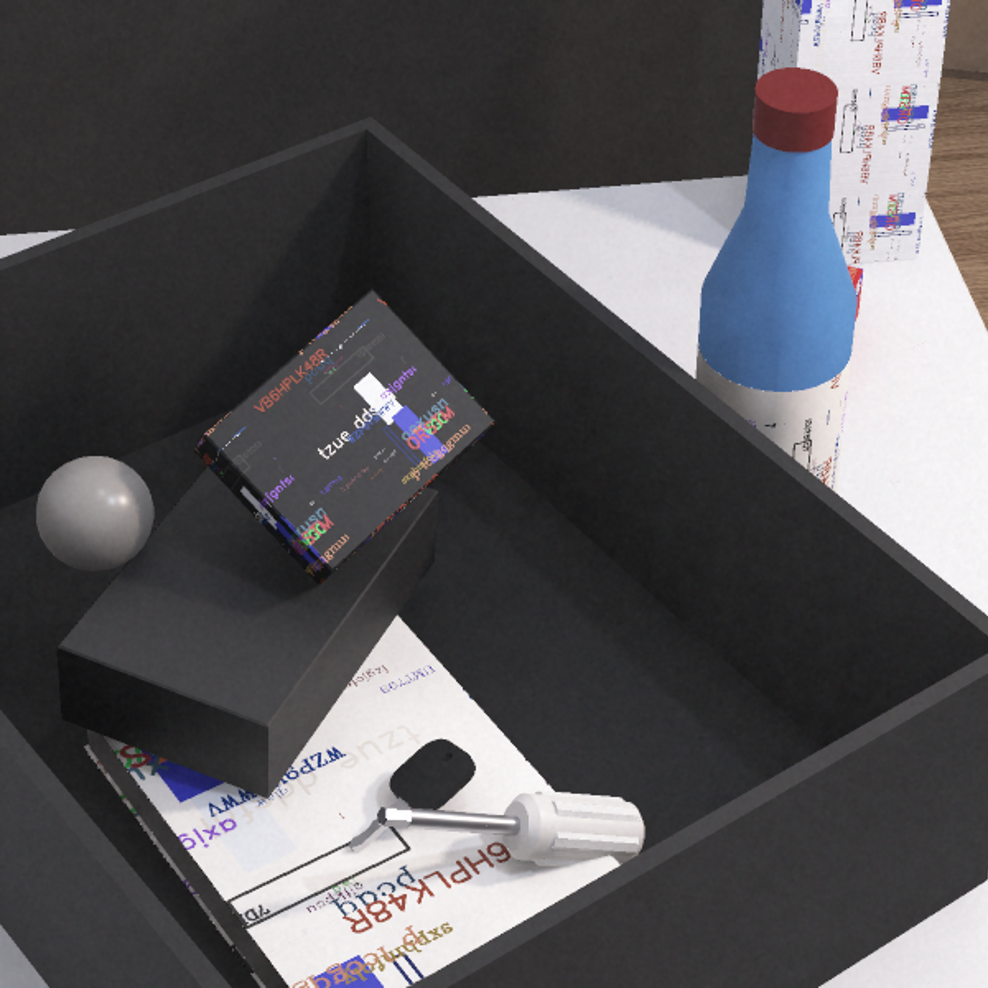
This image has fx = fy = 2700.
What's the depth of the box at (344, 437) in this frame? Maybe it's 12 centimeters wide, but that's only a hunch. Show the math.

True size ≈ 8.9 cm
Edge pixels: (255, 516), (432, 353)
Apparent size = √((432 - 255)² + (516 - 353)²) = 241 px
Distance = focal length × true size / apparent size = 2700 × 8.9 / 241 = 99.7 cm
